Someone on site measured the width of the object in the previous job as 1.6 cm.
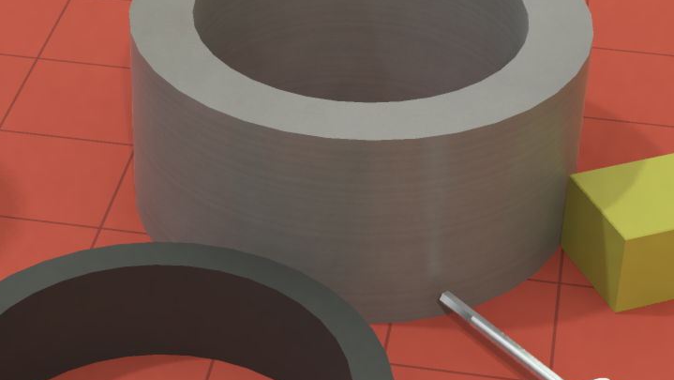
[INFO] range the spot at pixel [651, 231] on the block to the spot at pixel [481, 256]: 4 cm.
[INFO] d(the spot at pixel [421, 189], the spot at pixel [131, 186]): 9 cm.
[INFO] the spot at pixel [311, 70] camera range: 49 cm.
